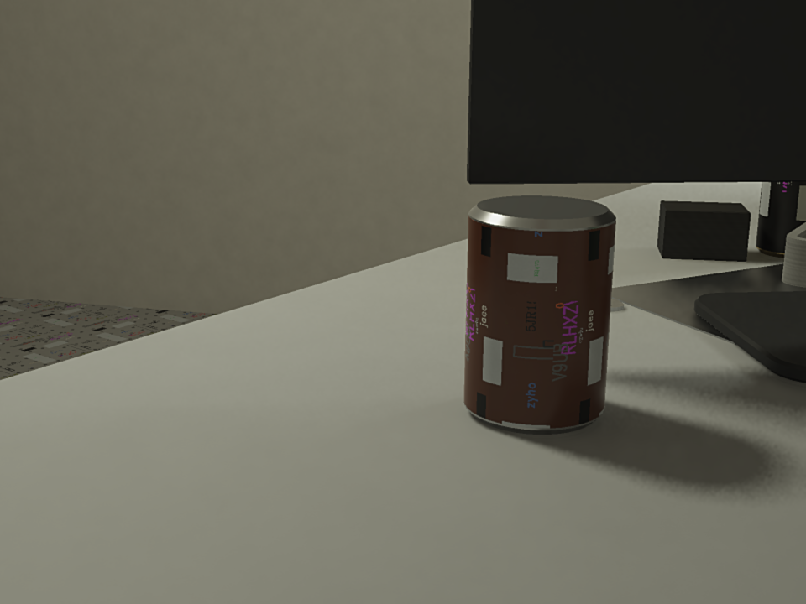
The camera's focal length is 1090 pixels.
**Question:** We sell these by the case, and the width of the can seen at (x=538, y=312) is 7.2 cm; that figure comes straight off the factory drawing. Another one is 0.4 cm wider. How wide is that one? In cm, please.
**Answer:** 7.6 cm

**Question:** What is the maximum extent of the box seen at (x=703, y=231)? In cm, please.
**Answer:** 7.3 cm

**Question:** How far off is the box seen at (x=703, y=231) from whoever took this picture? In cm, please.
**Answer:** 91.3 cm

